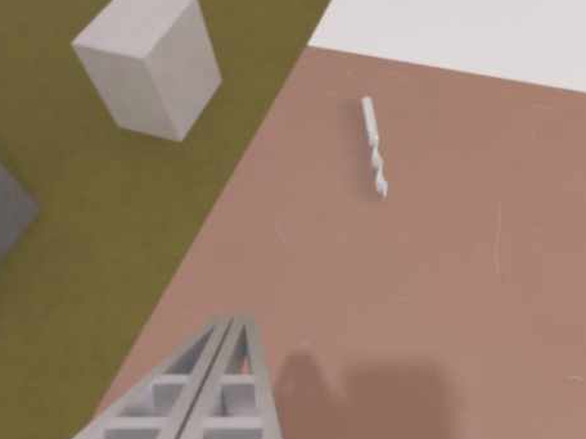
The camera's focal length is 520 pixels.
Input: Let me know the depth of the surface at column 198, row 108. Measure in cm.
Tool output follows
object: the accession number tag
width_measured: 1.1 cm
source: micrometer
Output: 164.2
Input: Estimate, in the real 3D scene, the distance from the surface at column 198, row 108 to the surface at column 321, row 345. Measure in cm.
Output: 149.9
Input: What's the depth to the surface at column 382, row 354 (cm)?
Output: 22.6
